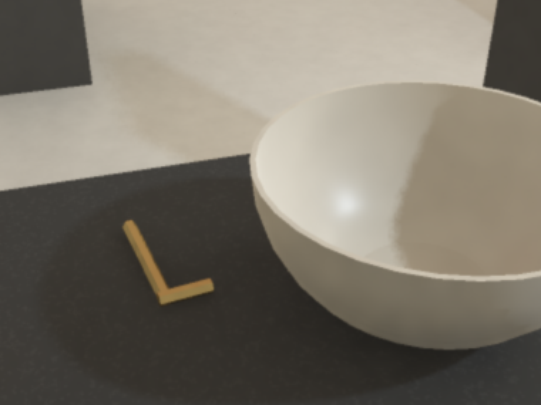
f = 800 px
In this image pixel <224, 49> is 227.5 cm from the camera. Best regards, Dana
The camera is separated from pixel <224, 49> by 227.5 cm.
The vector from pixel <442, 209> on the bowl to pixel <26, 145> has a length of 154.2 cm.
